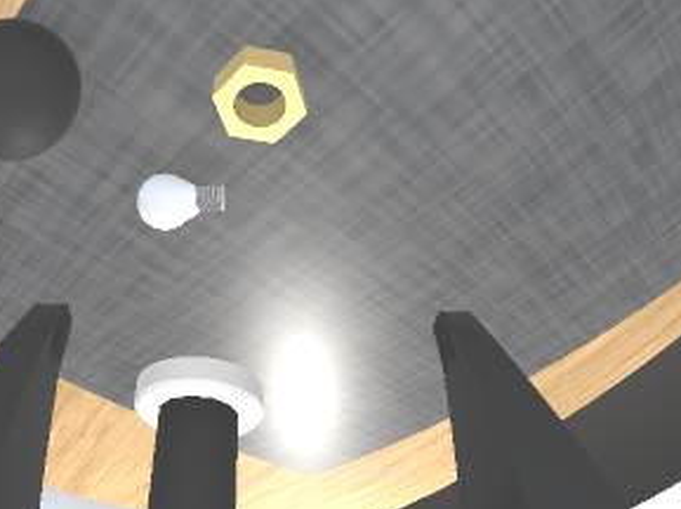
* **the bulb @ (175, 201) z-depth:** 23 centimeters
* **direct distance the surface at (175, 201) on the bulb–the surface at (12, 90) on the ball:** 9 centimeters
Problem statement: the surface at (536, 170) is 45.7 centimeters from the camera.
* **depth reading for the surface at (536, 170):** 45.7 centimeters
